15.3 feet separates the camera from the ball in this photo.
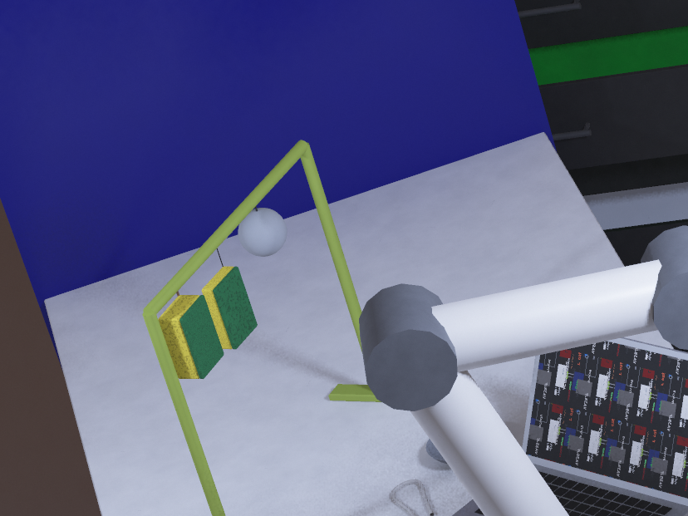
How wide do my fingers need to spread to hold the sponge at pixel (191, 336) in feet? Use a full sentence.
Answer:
Edge to edge, the sponge at pixel (191, 336) spans 0.2 feet.
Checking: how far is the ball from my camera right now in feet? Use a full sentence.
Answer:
The depth of the ball is 15.3 feet.
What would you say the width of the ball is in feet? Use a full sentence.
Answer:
In reality, the ball is 0.2 feet wide.
